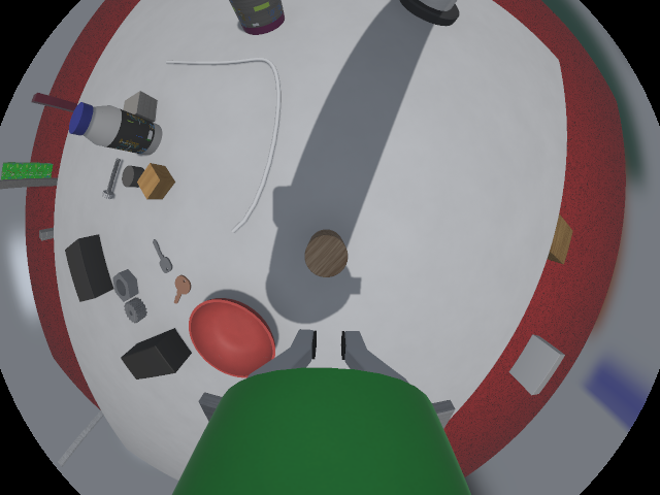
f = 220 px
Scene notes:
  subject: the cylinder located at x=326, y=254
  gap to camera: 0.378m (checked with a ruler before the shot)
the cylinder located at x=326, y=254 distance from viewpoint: 0.378m
